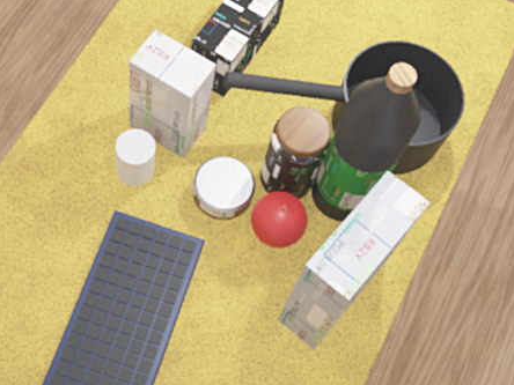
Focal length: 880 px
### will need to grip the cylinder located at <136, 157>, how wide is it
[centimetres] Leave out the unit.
5.1

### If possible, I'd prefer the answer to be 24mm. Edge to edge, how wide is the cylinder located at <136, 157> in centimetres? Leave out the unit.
5.1

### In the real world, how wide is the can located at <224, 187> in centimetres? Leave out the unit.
8.4

